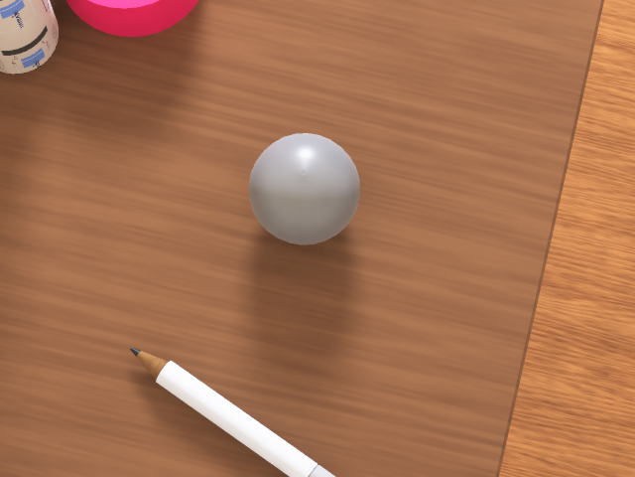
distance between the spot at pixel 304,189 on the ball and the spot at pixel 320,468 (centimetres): 16
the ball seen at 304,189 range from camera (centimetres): 112
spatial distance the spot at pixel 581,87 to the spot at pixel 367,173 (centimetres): 15
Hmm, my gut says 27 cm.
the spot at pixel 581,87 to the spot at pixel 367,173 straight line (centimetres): 15
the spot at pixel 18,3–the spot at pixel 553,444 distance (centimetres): 111
